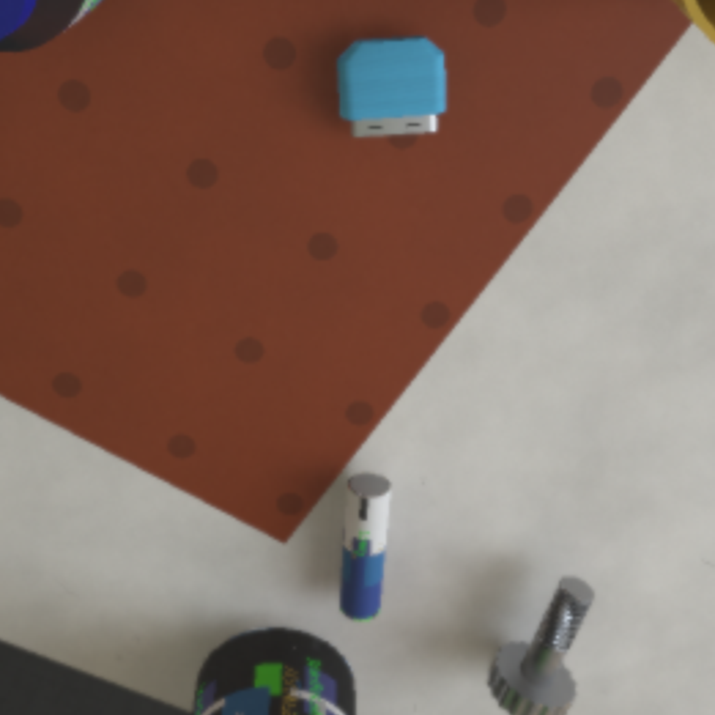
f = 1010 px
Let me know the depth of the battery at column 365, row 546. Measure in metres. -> 0.436 m
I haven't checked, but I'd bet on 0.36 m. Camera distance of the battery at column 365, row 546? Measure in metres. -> 0.436 m
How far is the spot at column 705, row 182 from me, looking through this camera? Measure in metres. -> 0.385 m
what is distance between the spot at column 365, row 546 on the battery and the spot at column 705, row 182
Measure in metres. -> 0.202 m
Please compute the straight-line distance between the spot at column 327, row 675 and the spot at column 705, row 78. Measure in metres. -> 0.294 m
